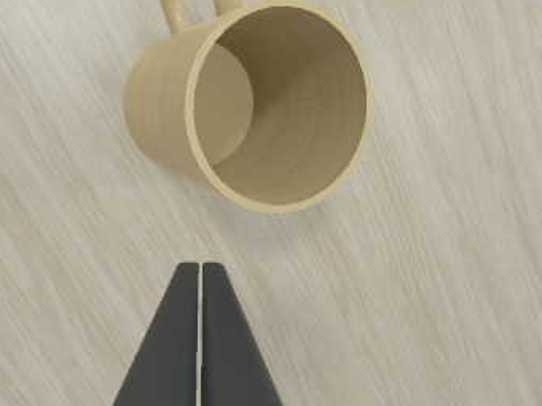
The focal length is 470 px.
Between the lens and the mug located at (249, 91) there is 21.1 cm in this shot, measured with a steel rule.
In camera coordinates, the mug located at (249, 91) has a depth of 21.1 cm.
